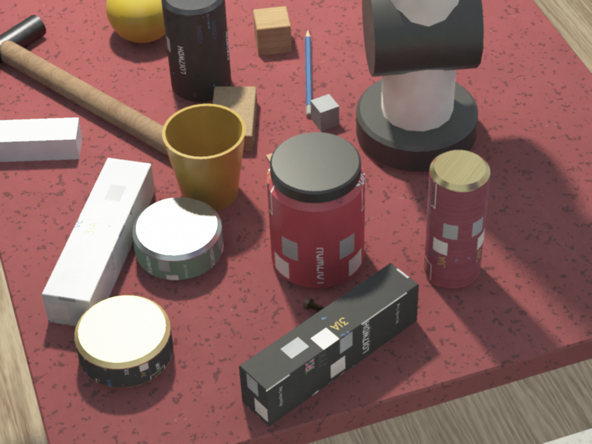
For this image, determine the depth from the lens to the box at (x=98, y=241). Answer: I'd estimate 125.9 cm.
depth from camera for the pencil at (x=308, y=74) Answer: 147.7 cm, roughly.
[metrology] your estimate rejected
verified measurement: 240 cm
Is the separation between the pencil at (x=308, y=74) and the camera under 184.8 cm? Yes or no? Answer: No
